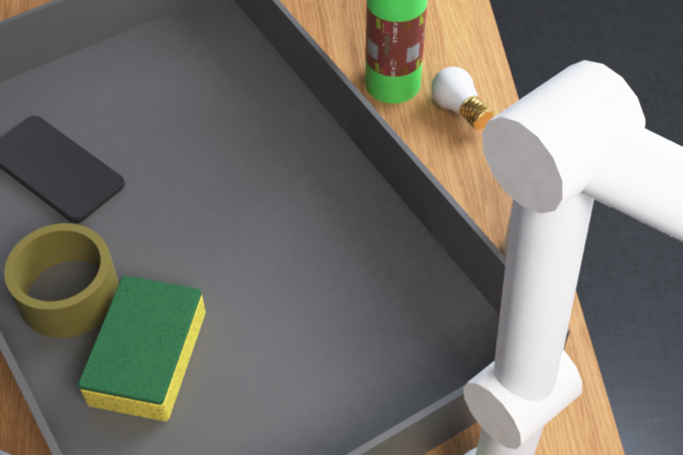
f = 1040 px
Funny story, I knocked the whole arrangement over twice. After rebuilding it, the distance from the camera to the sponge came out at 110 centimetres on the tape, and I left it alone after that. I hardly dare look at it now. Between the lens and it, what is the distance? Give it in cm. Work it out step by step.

Distance from the camera ≈ 110.0 cm (your figure)
No estimate is needed, so the answer is 110.0 cm.
